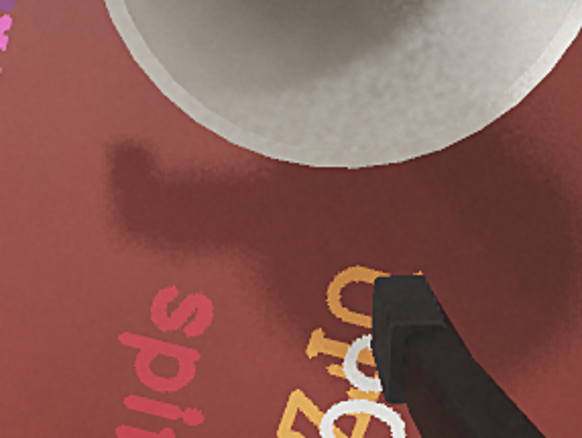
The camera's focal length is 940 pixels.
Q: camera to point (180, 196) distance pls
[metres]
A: Point (180, 196) has a depth from the camera of 0.256 m.
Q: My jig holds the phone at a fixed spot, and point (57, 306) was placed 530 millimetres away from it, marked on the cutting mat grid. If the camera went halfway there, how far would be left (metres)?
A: That would be 0.265 m.
